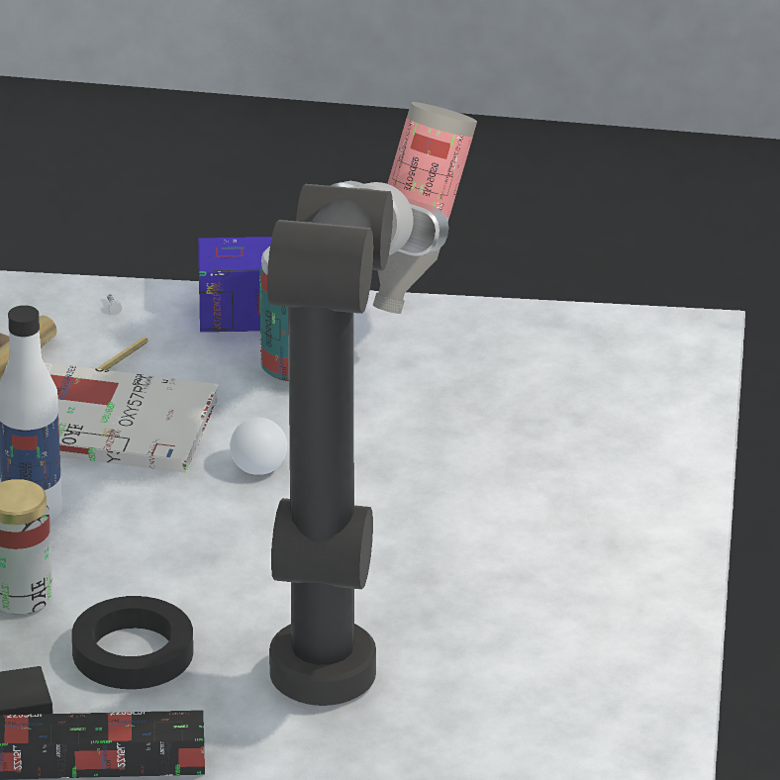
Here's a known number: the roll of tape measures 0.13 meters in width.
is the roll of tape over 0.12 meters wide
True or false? true
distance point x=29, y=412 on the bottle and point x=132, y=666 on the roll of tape 0.35 meters
